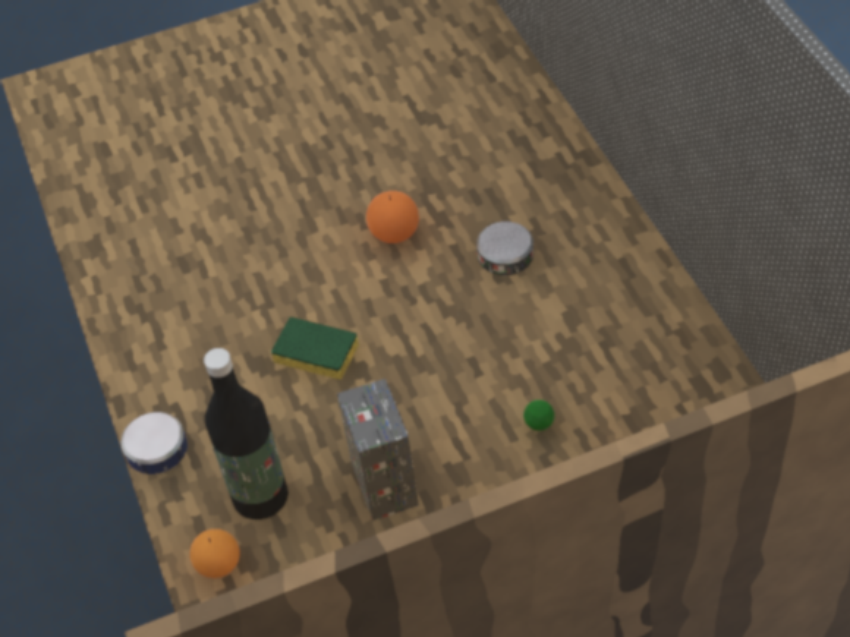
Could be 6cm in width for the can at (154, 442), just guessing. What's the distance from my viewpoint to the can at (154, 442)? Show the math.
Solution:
True size ≈ 8.1 cm
Edge pixels: (125, 453), (183, 433)
Size in the image = √((183 - 125)² + (453 - 433)²) = 61 px
Focal length ≈ 1410 px
Depth = focal length · true size / size in the image = 1410 · 8.1 / 61 = 187.2 cm
